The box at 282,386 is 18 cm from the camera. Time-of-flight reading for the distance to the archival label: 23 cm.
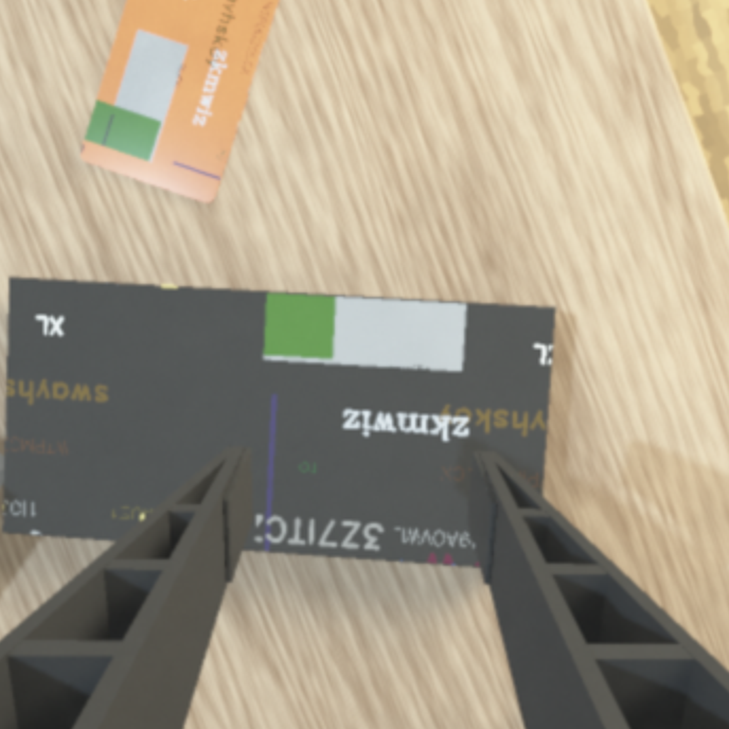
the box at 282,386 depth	18 cm
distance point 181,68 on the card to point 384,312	10 cm
